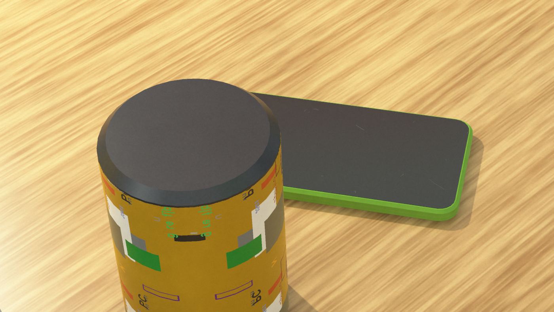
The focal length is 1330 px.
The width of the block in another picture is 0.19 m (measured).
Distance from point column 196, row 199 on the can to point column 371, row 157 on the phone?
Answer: approximately 0.174 m
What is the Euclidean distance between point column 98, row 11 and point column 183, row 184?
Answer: approximately 0.285 m
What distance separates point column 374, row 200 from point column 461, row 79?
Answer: approximately 0.11 m
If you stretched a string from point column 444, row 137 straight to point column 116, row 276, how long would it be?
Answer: approximately 0.18 m
